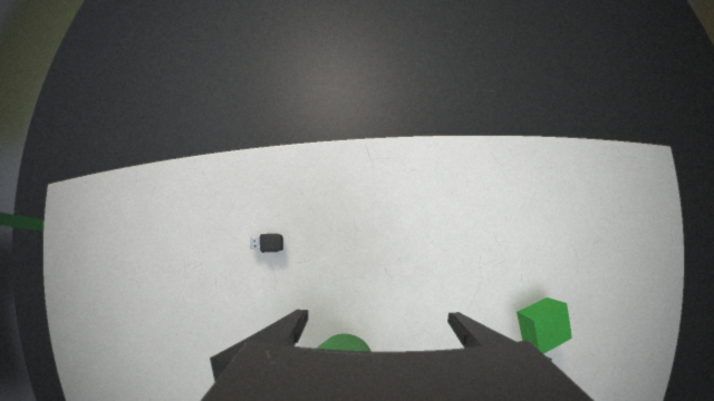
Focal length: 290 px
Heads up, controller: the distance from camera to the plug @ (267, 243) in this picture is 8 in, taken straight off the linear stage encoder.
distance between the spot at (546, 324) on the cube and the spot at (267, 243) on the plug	8 in
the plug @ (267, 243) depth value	8 in
